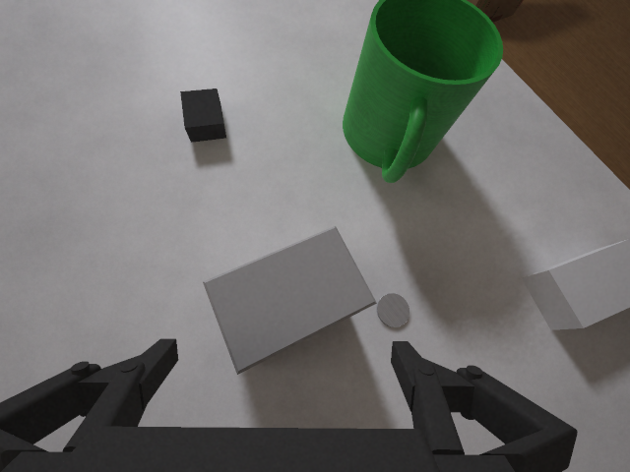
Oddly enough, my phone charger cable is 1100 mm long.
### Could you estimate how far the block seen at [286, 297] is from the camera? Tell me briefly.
Along the camera's viewing axis, the block seen at [286, 297] is 139 mm out.

